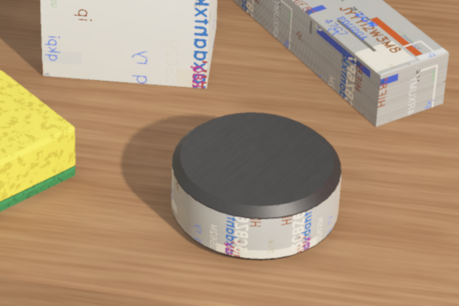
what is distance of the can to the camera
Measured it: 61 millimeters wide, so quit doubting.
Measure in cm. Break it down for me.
Real size = 6.1 cm (your figure)
Endpoints: (172, 184), (339, 188)
Apparent size = √((339 − 172)² + (188 − 184)²) = 167 px
Focal length ≈ 1780 px
Distance from the camera = focal length × real size / apparent size = 1780 × 6.1 / 167 = 65.0 cm
